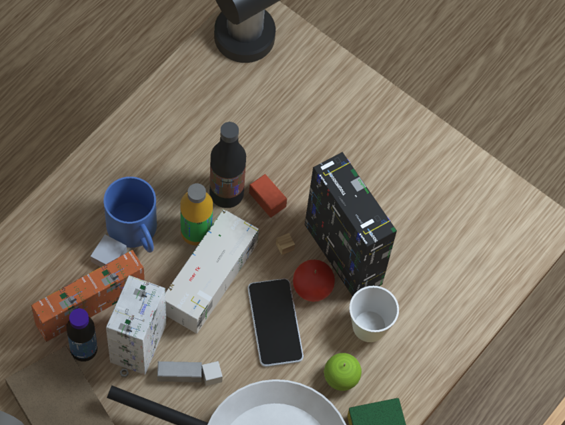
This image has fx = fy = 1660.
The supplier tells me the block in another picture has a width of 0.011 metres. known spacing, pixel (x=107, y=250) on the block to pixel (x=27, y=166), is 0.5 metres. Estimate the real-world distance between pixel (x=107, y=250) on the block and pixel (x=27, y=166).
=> 0.5 metres
